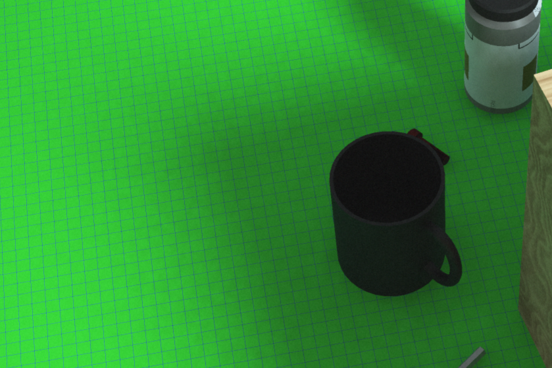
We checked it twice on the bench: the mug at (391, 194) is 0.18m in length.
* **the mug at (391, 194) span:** 0.18m
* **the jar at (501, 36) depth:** 1.69m
